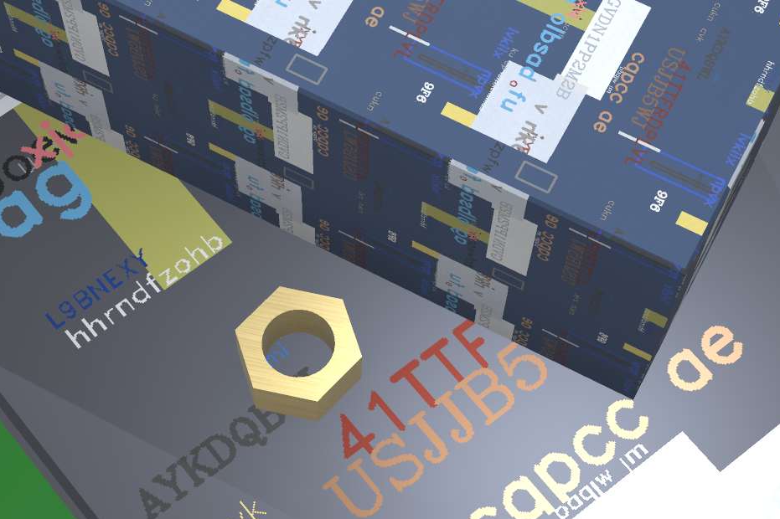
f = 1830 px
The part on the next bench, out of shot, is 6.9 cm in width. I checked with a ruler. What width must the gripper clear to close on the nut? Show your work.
Distance from the camera ≈ 41.4 cm
Opposite edges: (244, 371), (355, 336)
Size in pixels = √((355 − 244)² + (371 − 336)²) = 116 px
Real size = distance from the camera × size in pixels / focal length = 41.4 × 116 / 1830 = 2.6 cm
